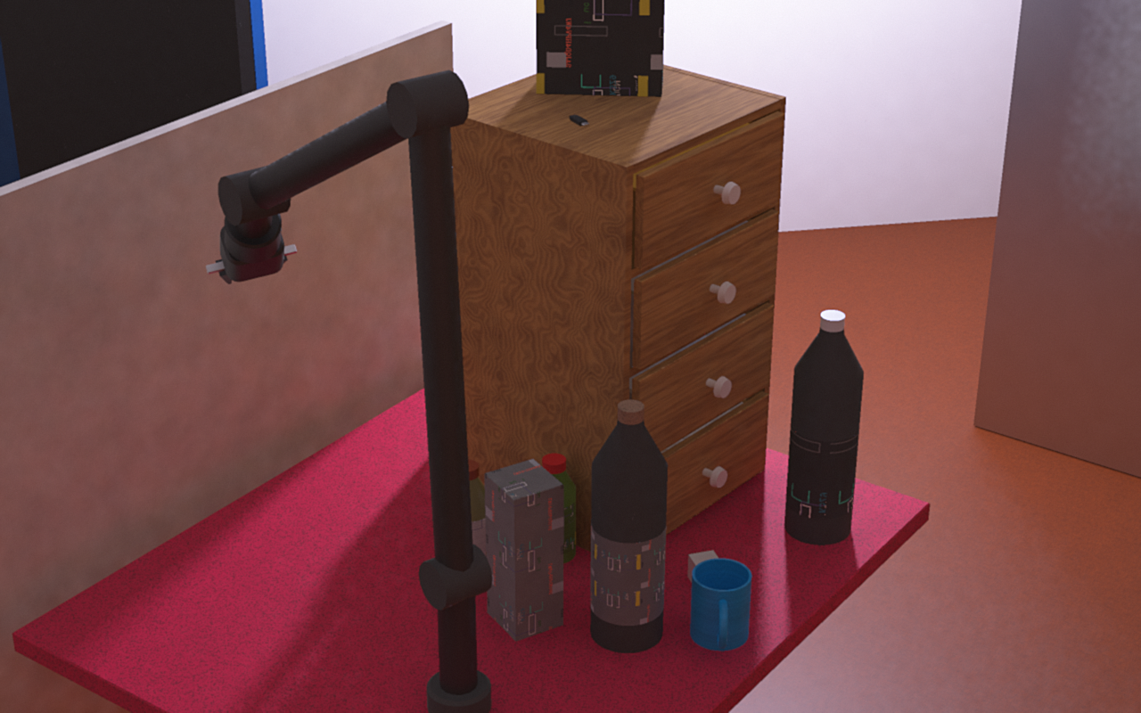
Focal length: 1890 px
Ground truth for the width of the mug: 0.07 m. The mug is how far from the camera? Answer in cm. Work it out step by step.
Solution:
Physical size ≈ 7.0 cm, as given
Opposite edges: (690, 603), (749, 605)
Size in the image = √((749 − 690)² + (605 − 603)²) = 59 px
Distance = focal length × physical size ÷ size in the image = 1890 × 7.0 ÷ 59 = 224.2 cm
